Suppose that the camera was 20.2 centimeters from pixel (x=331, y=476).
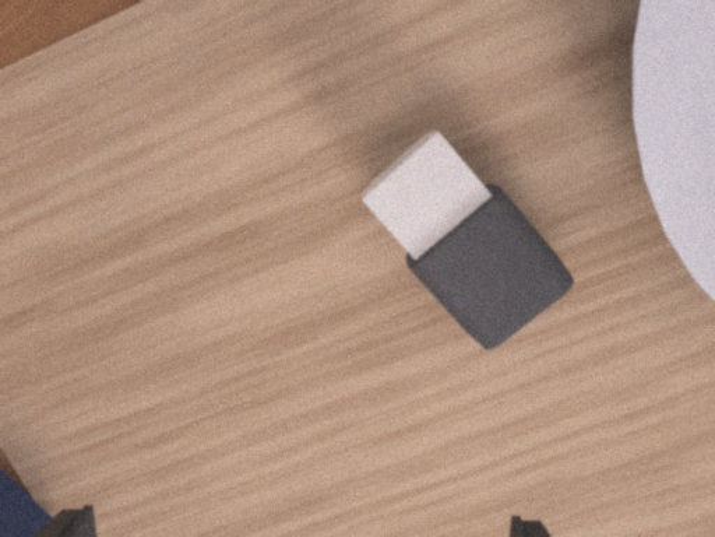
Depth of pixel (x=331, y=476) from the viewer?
20.2 centimeters
